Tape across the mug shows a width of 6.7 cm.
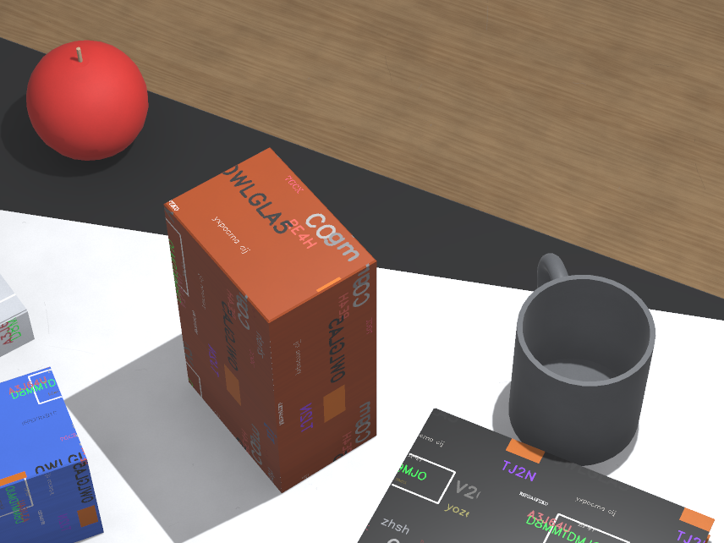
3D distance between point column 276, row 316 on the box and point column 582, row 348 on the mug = 21.7 cm
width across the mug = 6.7 cm
